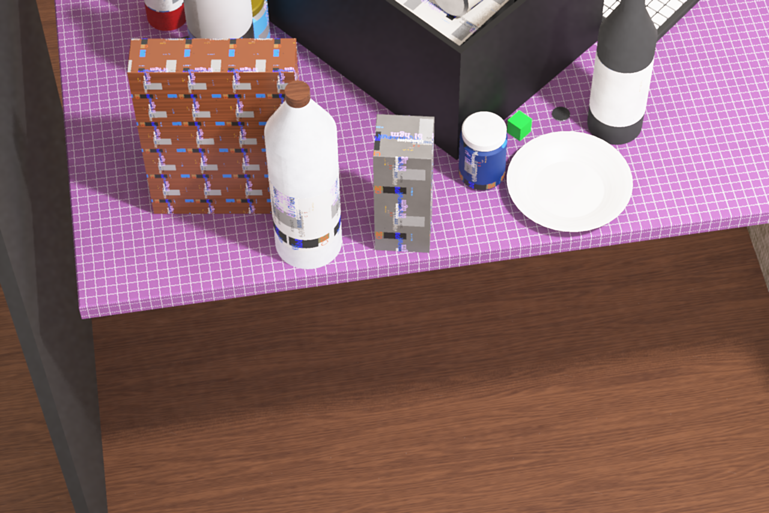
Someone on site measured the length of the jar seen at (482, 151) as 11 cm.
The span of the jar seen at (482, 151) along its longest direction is 11 cm.
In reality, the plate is 17 cm wide.
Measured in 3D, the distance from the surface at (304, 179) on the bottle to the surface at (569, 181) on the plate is 43 cm.
